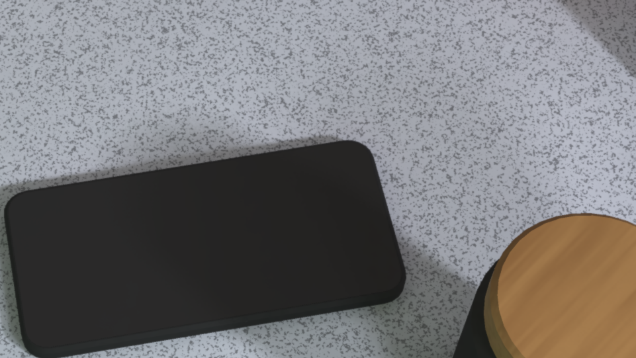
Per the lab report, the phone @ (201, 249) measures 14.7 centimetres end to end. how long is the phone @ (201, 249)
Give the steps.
True span ≈ 14.7 cm (from the question)
So the length is 14.7 cm.
